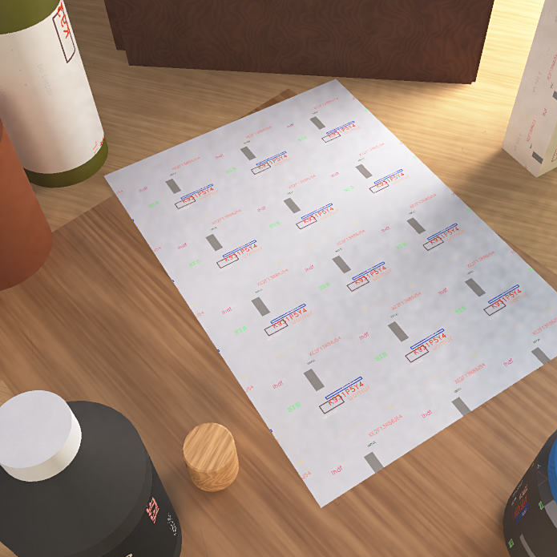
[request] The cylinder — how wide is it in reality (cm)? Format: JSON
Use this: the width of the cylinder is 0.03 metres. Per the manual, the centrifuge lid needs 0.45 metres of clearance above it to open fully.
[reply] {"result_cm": 3}
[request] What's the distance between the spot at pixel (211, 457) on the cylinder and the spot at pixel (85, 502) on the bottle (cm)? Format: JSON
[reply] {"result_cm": 12.4}
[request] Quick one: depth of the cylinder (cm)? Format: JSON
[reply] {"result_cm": 42.5}
